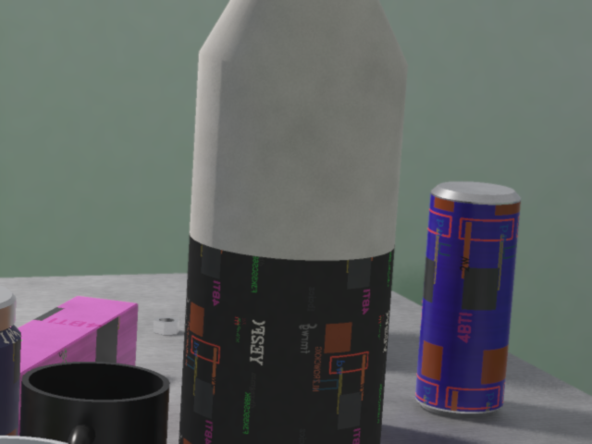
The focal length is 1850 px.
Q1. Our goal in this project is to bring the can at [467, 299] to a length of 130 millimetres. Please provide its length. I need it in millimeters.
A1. about 139 millimeters

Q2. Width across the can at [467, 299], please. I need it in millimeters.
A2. about 53 millimeters

